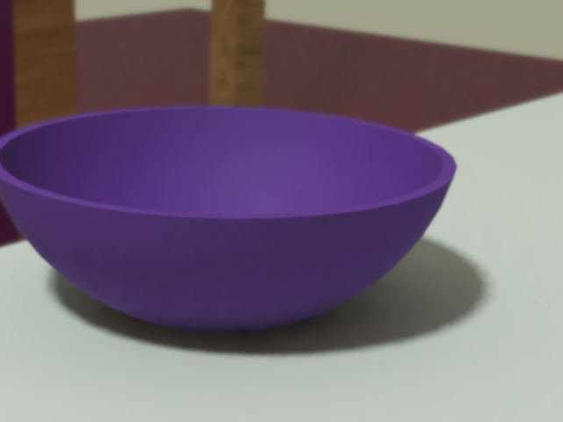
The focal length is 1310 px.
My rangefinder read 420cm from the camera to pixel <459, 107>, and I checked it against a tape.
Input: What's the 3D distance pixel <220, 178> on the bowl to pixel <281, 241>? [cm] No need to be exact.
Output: 9
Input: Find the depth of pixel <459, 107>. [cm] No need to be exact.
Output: 420
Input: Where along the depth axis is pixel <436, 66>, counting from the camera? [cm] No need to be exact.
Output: 496
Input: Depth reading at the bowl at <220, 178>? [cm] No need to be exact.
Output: 33
